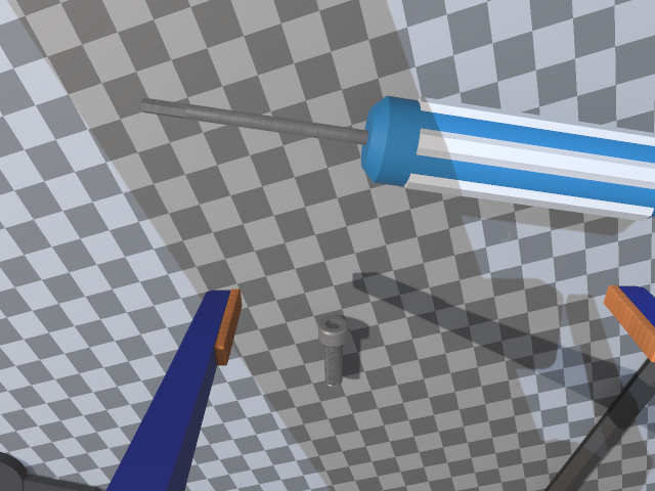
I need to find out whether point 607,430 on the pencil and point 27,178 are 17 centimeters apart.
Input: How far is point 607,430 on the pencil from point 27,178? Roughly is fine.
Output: ~20 centimeters
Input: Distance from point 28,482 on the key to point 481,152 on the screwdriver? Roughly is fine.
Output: ~20 centimeters
